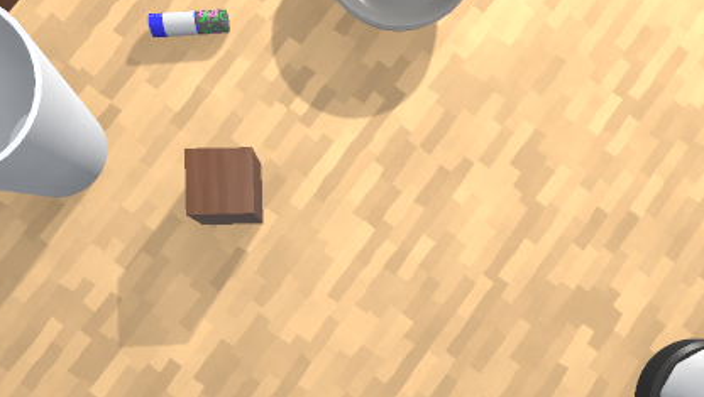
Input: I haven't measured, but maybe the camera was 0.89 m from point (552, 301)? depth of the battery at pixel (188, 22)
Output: roughly 0.367 m
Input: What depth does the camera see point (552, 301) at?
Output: roughly 0.35 m
